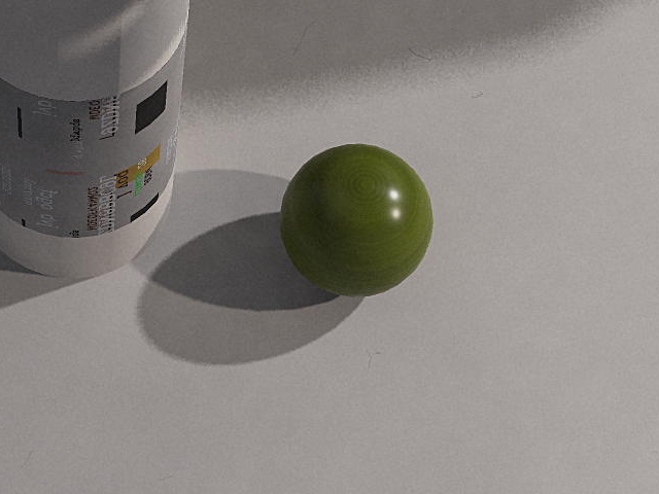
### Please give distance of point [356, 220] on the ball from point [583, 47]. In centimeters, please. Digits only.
18.6

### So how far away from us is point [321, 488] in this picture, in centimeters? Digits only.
94.8

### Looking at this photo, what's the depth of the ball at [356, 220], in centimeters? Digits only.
93.6

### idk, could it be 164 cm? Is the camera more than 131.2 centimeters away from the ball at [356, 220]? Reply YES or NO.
NO.

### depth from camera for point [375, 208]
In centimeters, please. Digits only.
93.7

